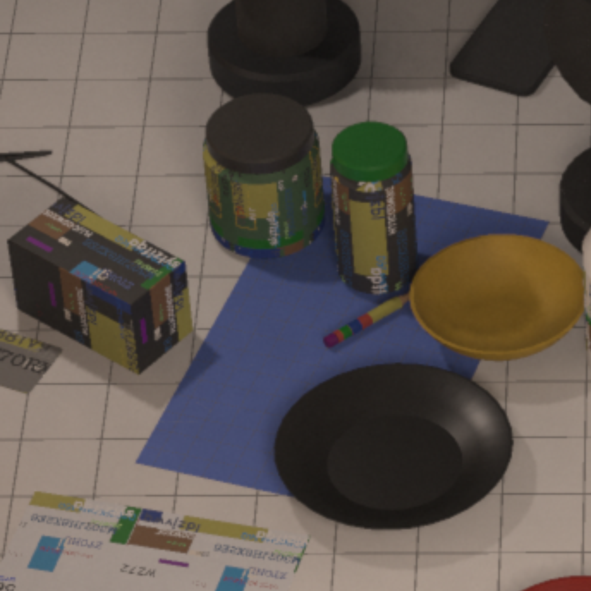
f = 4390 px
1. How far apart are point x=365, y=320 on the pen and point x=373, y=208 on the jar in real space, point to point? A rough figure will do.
It's about 9 centimetres.
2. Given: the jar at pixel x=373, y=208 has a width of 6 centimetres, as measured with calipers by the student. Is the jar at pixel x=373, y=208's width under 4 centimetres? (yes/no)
No
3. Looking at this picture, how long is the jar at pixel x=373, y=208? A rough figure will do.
It's 14 centimetres long.
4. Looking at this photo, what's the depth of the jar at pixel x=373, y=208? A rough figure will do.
333 centimetres from the camera.
